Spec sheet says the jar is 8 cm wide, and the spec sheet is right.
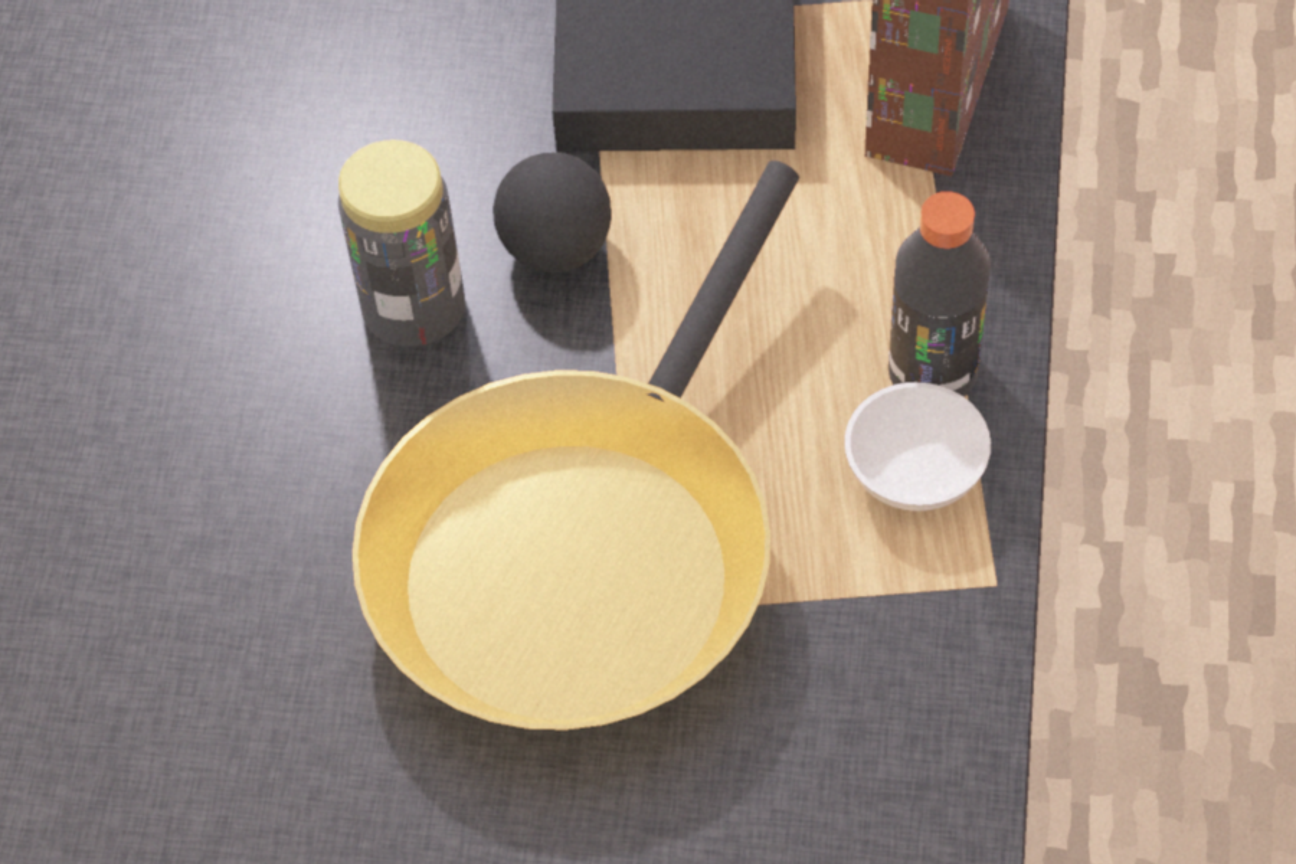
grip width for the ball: 9 cm.
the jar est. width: 8 cm.
